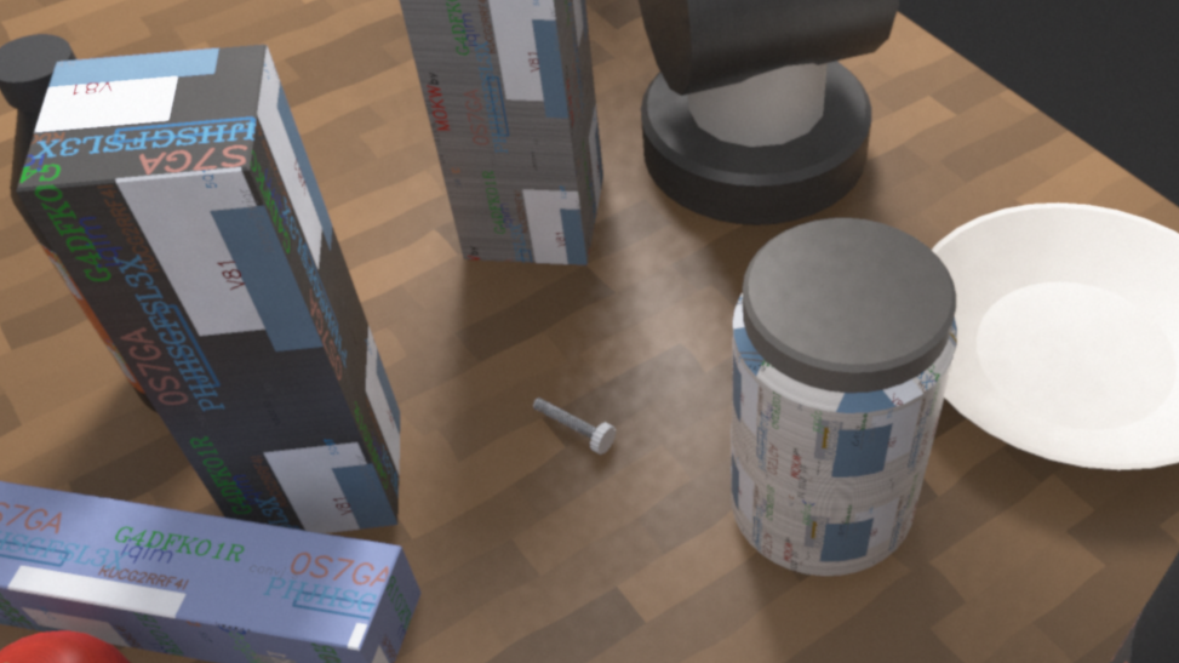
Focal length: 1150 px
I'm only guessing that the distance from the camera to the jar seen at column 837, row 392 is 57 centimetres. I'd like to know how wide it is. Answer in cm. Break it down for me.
Distance from the camera ≈ 42.9 cm
Opposite edges: (732, 393), (942, 400)
Span in pixels = sqrt((942 - 732)^2 + (400 - 393)^2) = 210 px
True span = distance from the camera * span in pixels / focal length = 42.9 * 210 / 1150 = 7.8 cm
